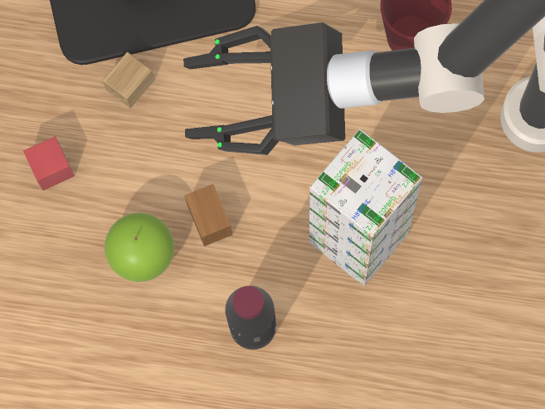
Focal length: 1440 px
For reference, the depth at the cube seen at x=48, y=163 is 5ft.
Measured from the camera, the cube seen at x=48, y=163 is 5ft away.
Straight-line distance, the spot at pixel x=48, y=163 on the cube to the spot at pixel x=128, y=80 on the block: 0.4ft.
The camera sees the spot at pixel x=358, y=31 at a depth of 5.2ft.
